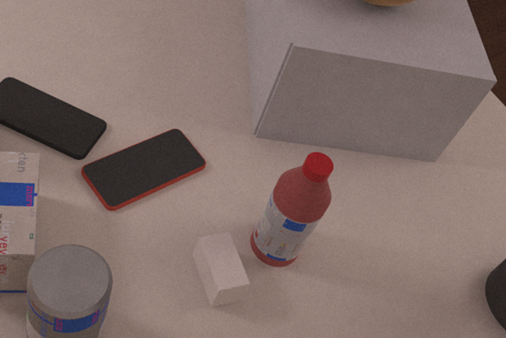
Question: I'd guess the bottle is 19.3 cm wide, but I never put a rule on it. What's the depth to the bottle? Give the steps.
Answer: Actual span ≈ 5.9 cm
Opposite edges: (271, 194), (317, 222)
Apparent span = √((317 − 271)² + (222 − 194)²) = 54 px
Focal length ≈ 670 px
Distance = focal length × actual span / apparent span = 670 × 5.9 / 54 = 73.2 cm
